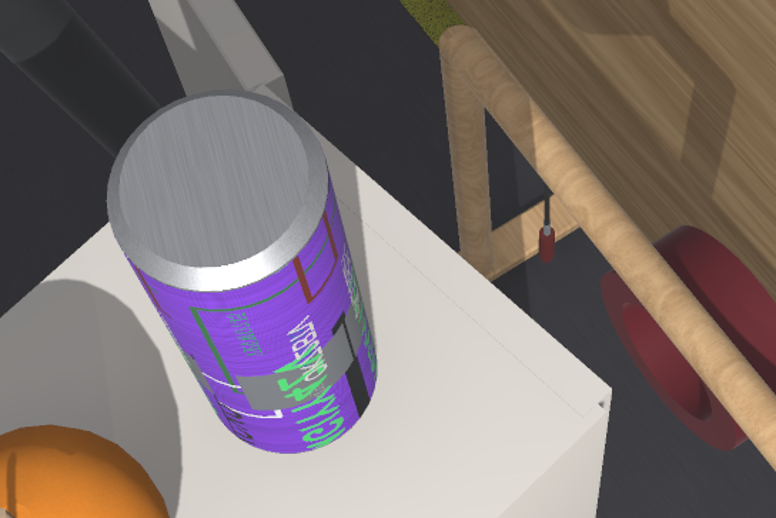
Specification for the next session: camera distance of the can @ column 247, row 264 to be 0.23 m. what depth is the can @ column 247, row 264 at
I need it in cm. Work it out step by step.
Real size ≈ 5.0 cm
Edges: (164, 322), (341, 220)
Size in pixels = √((341 − 164)² + (322 − 220)²) = 204 px
Focal length ≈ 1550 px
Depth = focal length × real size ÷ size in pixels = 1550 × 5.0 ÷ 204 = 38.0 cm
